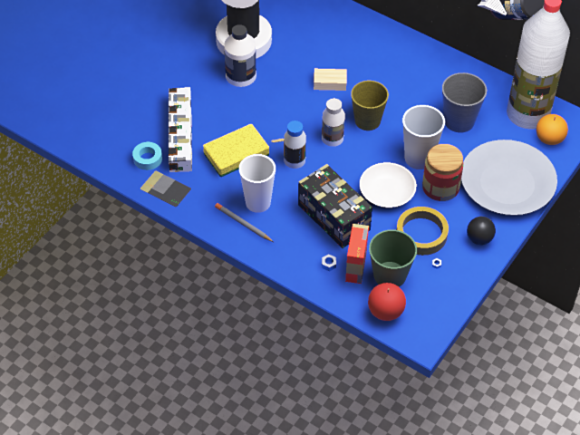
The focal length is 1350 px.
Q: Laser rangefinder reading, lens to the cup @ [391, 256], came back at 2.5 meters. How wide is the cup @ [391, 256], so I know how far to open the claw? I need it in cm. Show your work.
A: Depth ≈ 250.0 cm (your figure)
Edges: (369, 254), (414, 260)
Size in pixels = √((414 - 369)² + (260 - 254)²) = 45 px
True size = depth × size in pixels / focal length = 250.0 × 45 / 1350 = 8.3 cm
